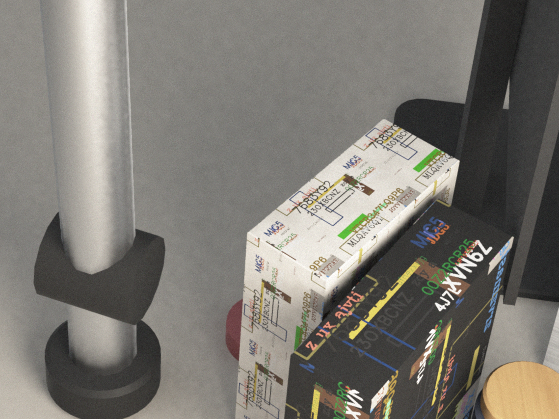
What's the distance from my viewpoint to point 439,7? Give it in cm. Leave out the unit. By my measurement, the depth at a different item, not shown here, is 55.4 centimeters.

151

